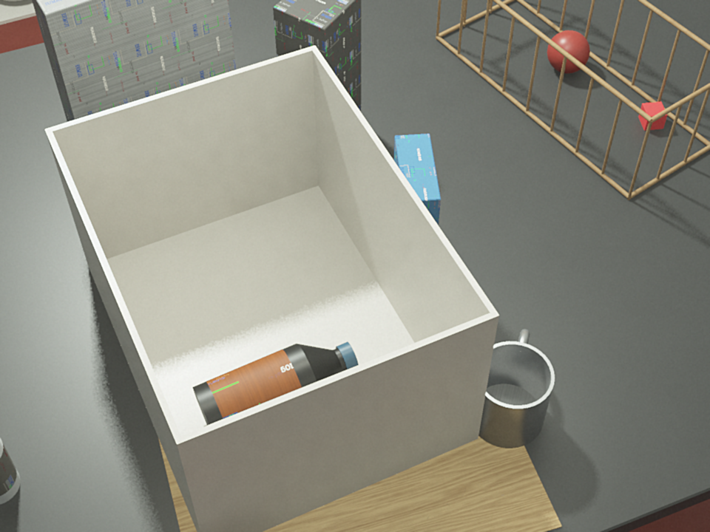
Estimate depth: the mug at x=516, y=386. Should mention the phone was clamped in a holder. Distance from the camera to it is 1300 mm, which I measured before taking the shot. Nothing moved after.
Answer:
1300 mm
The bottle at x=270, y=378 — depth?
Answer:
1213 mm
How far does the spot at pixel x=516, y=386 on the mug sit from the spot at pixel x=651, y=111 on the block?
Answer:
502 mm
